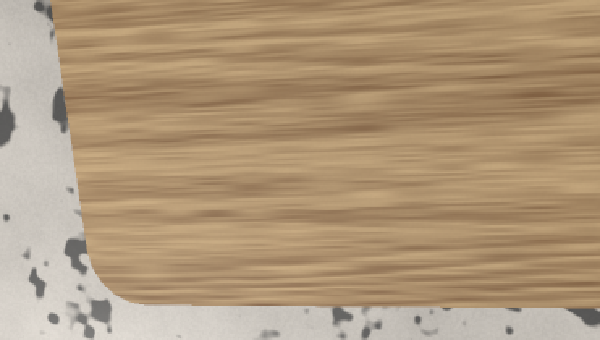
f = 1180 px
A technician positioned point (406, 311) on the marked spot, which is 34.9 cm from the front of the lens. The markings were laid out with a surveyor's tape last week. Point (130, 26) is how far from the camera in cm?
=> Depth: 35.3 cm.
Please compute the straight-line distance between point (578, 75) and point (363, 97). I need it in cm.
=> Straight line: 6 cm.
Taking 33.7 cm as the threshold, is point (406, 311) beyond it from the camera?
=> Yes.
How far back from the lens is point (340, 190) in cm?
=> The camera is 34.6 cm from point (340, 190).
